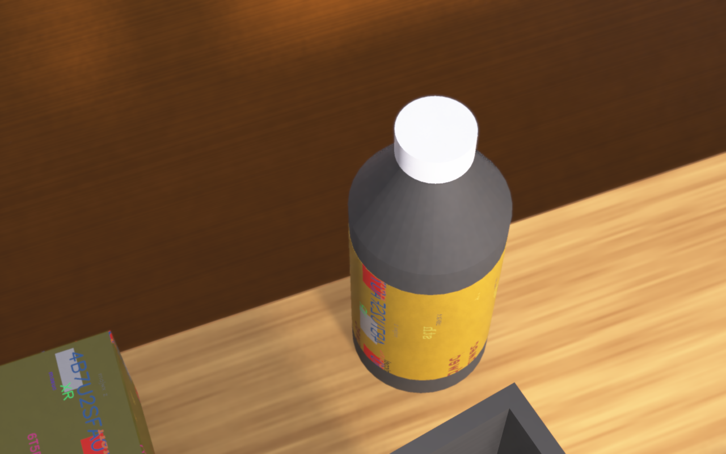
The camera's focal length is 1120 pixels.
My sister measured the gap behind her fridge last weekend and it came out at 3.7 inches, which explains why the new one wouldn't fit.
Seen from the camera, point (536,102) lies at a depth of 42.2 inches.
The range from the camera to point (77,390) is 18 inches.
